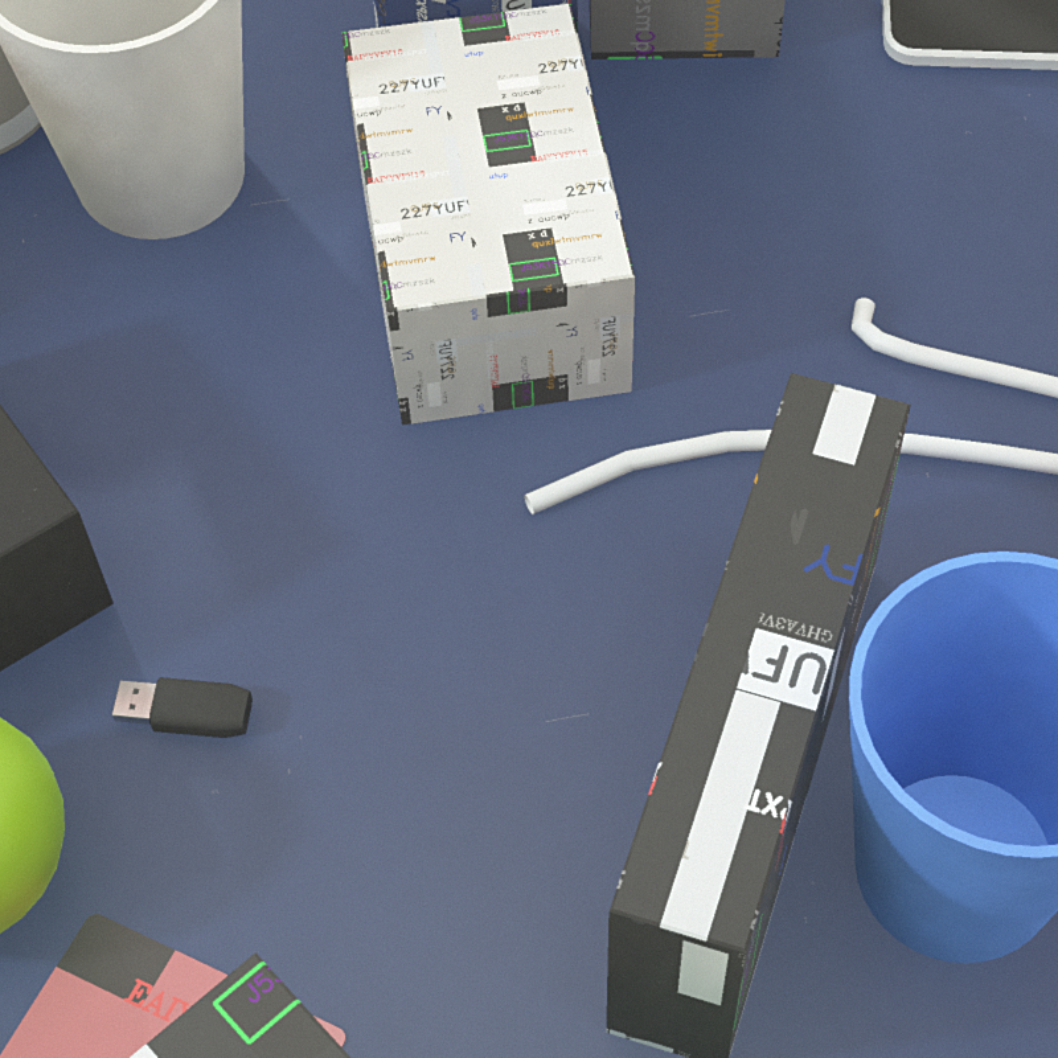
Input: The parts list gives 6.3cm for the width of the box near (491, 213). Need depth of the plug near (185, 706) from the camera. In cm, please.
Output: 54.2
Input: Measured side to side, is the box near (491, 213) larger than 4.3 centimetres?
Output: Yes
